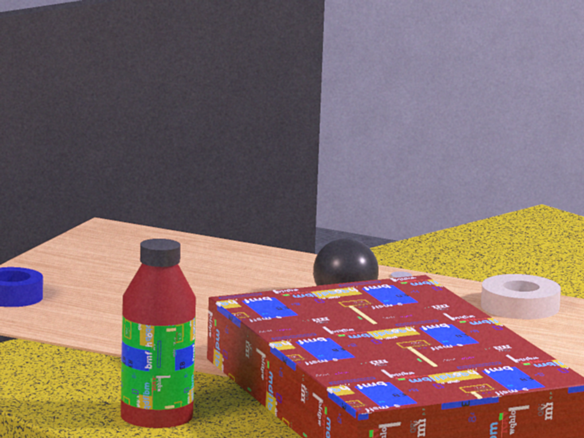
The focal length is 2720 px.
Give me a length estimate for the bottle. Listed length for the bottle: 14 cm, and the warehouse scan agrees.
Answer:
14 cm
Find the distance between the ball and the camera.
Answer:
roughly 227 cm
